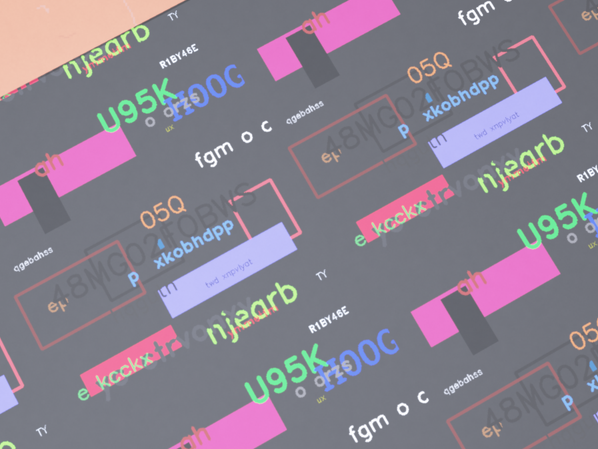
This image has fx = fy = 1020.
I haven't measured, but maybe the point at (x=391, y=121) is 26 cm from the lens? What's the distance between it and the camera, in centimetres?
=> Approximately 20.4 cm.
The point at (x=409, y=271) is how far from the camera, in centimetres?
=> Approximately 19.8 cm.
